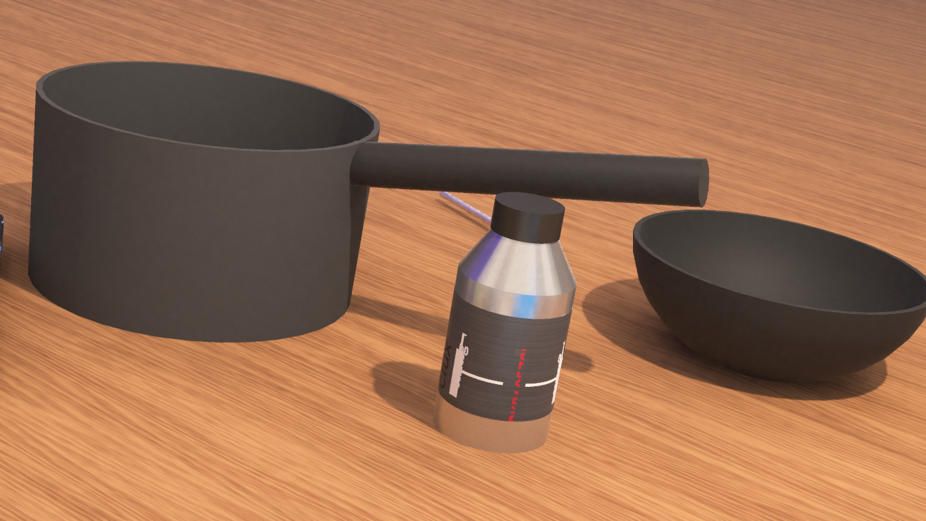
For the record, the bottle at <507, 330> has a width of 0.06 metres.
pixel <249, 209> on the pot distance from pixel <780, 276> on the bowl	0.392 metres
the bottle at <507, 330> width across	0.06 metres
